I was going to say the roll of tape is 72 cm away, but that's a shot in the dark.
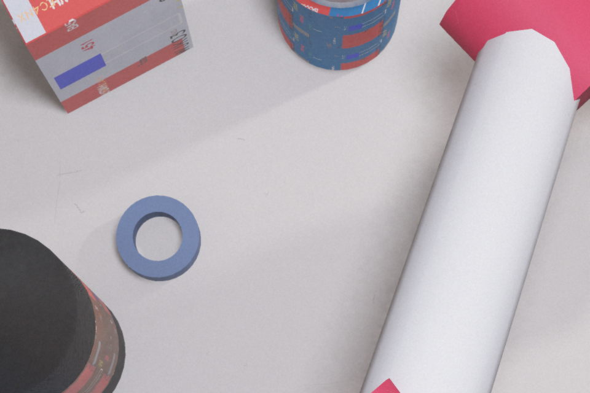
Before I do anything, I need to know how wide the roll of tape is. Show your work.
Depth ≈ 109.8 cm
Edges: (118, 251), (197, 225)
Size in the image = √((197 - 118)² + (251 - 225)²) = 83 px
Focal length ≈ 1710 px
Real size = depth · size in the image / focal length = 109.8 · 83 / 1710 = 5.3 cm
